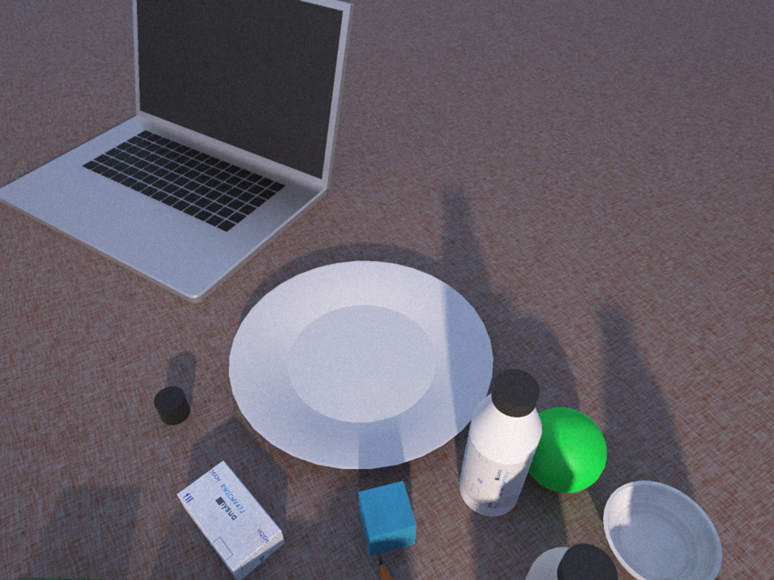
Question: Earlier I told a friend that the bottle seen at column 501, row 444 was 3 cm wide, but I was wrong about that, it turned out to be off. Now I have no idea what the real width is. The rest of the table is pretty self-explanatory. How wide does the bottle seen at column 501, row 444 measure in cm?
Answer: roughly 4.6 cm

